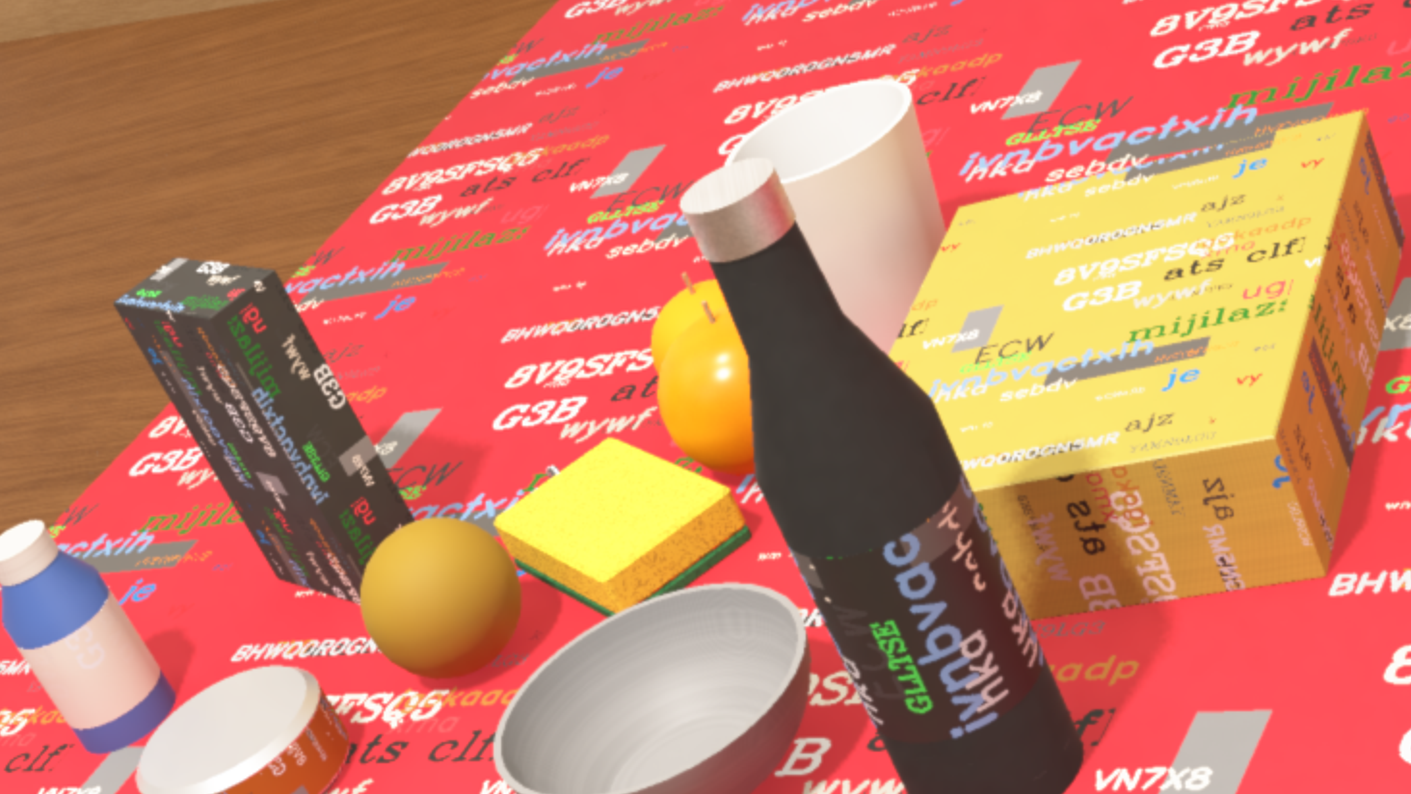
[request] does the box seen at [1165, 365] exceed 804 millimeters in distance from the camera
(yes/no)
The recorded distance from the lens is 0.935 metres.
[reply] yes
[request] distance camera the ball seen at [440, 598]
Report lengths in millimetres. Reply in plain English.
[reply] The camera is 1060 millimeters from the ball seen at [440, 598].
